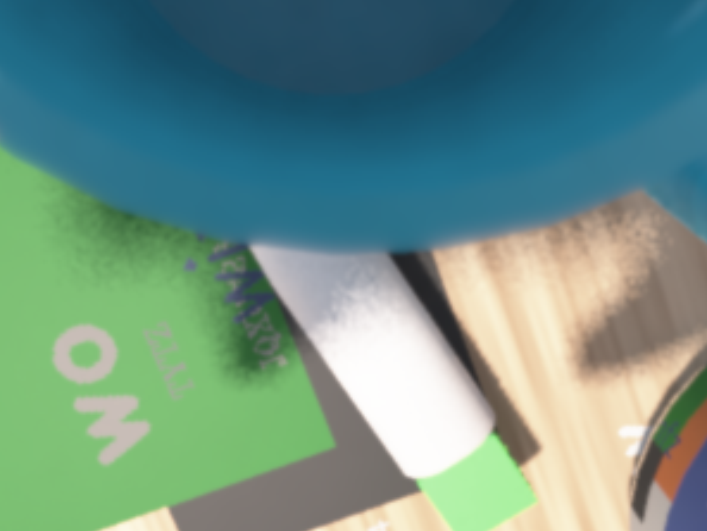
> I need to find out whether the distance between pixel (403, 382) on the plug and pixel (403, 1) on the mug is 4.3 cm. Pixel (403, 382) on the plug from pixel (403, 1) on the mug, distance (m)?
Looks like 0.05 meters.
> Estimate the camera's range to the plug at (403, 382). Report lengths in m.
Its depth is about 0.138 meters.
